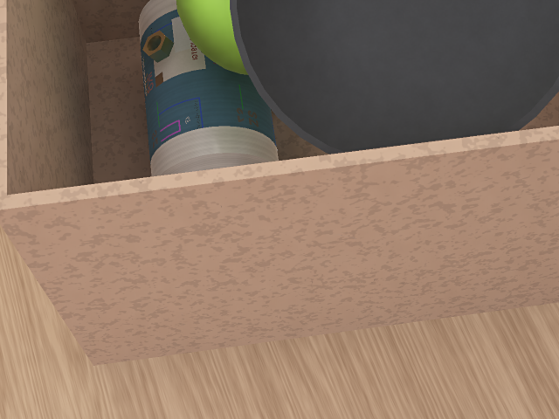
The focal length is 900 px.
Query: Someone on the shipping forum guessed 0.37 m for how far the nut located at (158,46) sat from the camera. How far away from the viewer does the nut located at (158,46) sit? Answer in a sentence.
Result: Seen from the camera, the nut located at (158,46) lies at a depth of 0.445 m.
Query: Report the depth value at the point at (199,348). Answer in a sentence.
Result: The camera sees the point at (199,348) at a depth of 0.444 m.
